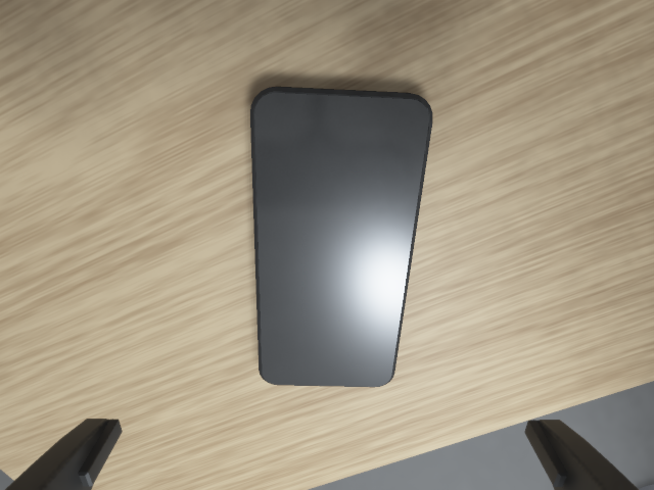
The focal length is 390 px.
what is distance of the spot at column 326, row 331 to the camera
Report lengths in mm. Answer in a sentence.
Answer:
It's roughly 199 millimetres from the lens.
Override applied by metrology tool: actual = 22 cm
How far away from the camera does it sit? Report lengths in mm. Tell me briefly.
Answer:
220 millimetres from the camera.
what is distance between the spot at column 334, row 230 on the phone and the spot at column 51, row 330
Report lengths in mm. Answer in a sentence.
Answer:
It comes to 175 millimetres.
